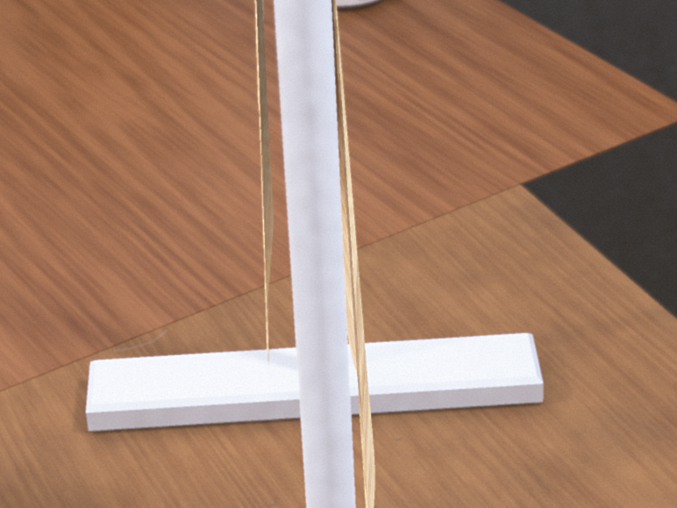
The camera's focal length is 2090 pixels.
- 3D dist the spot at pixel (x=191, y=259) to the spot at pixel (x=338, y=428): 51.4 cm
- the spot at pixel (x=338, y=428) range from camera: 31.7 cm
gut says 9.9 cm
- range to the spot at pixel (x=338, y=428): 31.7 cm
